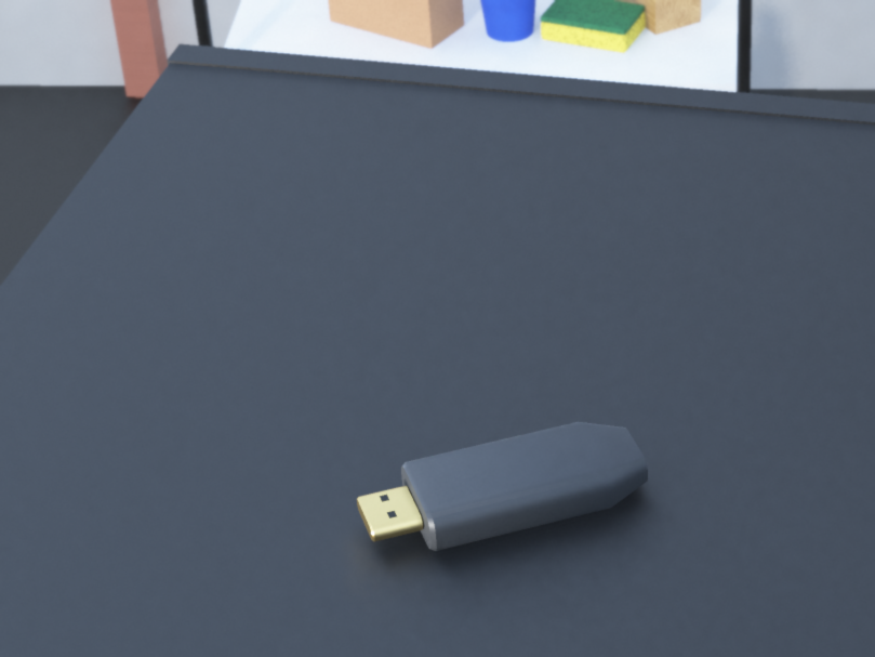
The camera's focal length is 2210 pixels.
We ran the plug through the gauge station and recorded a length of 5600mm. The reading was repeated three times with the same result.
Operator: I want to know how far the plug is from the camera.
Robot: 290mm
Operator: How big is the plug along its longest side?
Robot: About 38mm, going by the photo. Is 5600mm a typo?
